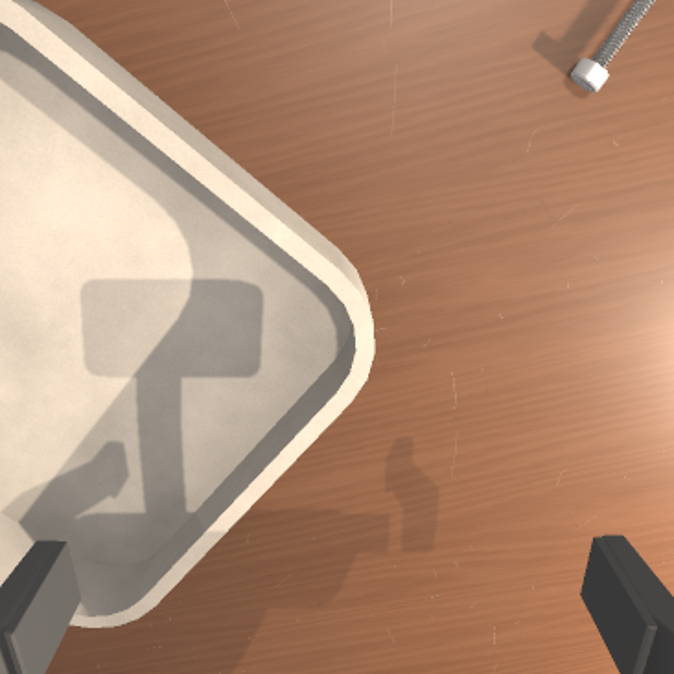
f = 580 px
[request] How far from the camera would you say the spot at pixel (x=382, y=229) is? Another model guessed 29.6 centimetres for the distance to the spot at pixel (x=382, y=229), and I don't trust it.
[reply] 23.3 centimetres
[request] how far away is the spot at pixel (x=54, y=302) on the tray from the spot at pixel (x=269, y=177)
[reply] 10.2 centimetres
